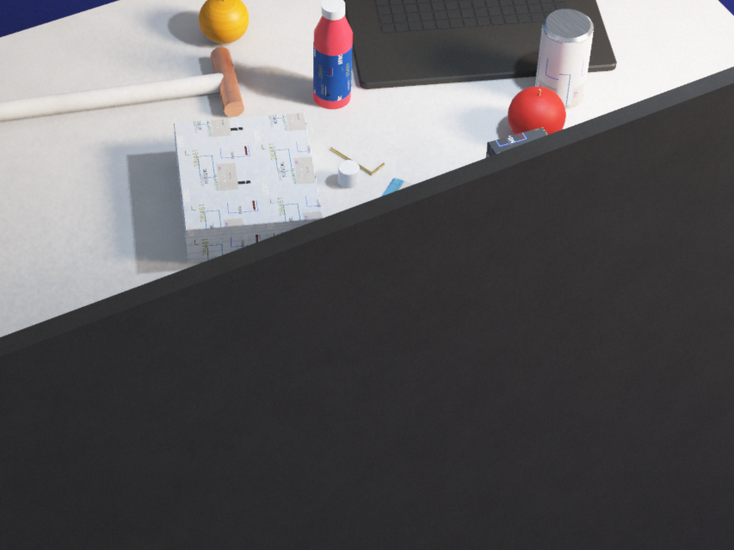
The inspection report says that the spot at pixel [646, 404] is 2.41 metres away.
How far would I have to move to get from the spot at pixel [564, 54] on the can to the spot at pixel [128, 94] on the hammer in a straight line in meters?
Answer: 0.61 metres
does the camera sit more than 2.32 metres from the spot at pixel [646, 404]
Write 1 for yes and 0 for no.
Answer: 1
